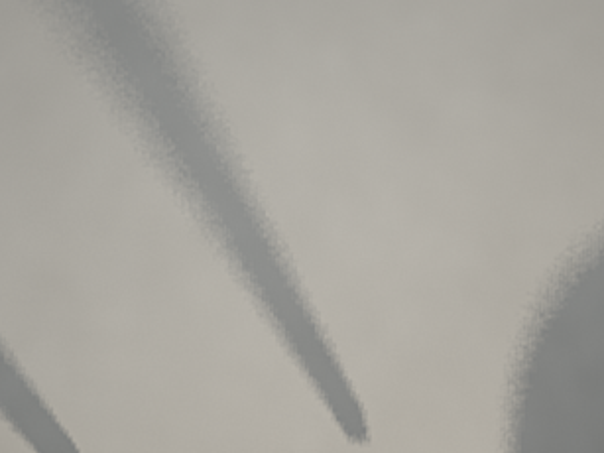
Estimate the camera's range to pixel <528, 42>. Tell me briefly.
It's 0.218 m away.
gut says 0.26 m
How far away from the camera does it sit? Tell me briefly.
About 0.218 m.
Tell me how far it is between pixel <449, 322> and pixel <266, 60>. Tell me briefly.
0.101 m or so.
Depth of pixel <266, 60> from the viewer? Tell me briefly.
Roughly 0.2 m from the viewpoint.
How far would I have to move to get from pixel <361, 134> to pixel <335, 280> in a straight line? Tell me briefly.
My estimate is 0.049 m.
